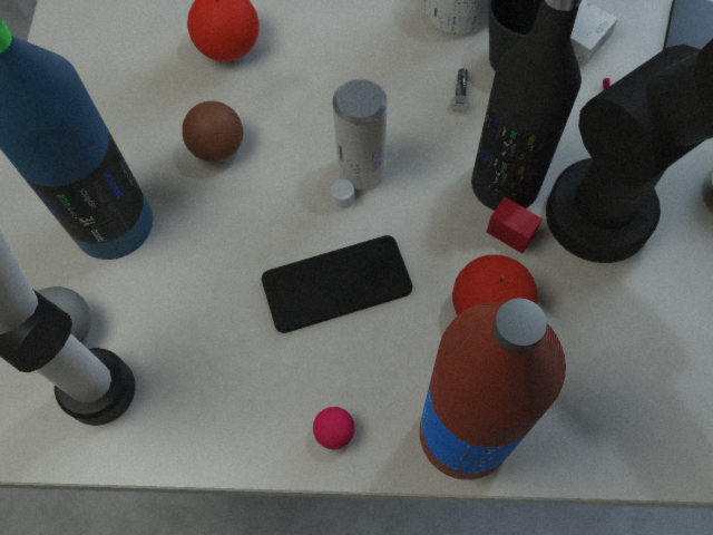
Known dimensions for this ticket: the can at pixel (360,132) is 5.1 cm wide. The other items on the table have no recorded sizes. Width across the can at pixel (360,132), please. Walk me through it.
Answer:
True span = 5.1 cm (given)
No estimate is needed, so the answer is 5.1 cm.
